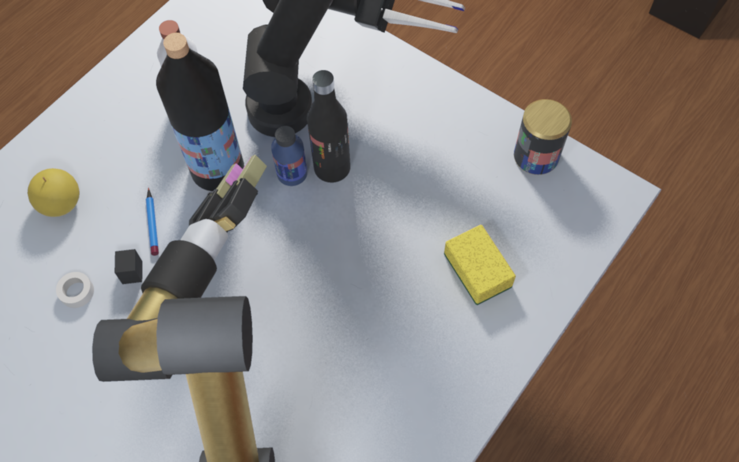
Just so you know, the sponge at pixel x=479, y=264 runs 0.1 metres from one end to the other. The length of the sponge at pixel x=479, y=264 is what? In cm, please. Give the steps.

Physical size: about 10.0 cm (given)
No estimate is needed, so the answer is 10.0 cm.
